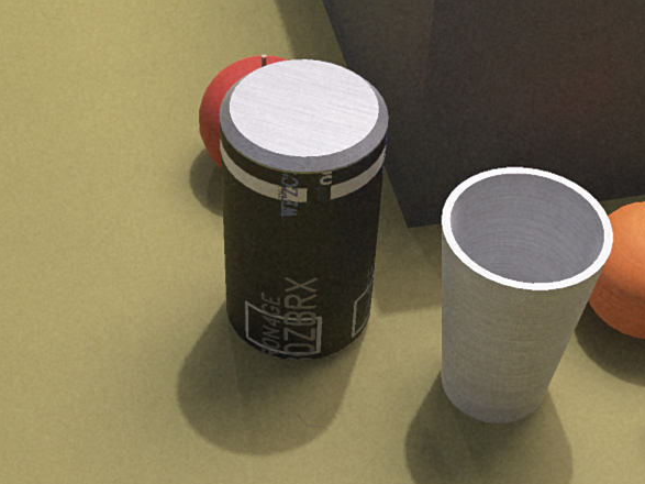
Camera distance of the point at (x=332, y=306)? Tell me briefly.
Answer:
The point at (x=332, y=306) sits 51.7cm from the camera.
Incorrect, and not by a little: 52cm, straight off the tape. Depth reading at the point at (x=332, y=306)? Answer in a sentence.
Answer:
The distance between the lens and the point at (x=332, y=306) is 52cm.
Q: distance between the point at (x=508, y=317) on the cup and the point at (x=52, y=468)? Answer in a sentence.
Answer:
The 3D distance between the point at (x=508, y=317) on the cup and the point at (x=52, y=468) comes to 19.7cm.
